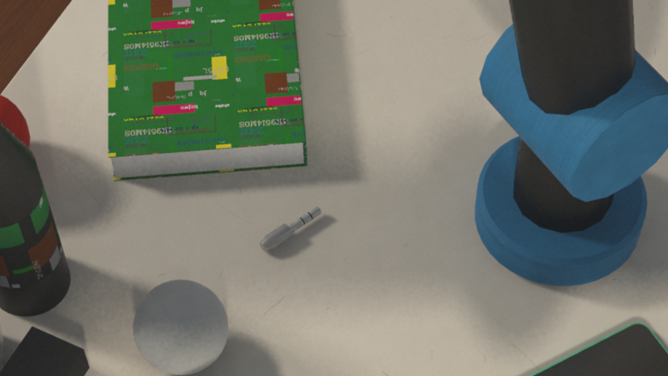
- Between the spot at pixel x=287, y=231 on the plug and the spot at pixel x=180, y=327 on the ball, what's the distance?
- Approximately 5.5 in.
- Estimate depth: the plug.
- About 42.6 in from the camera.
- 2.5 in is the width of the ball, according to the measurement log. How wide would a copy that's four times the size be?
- That comes to 10 in.
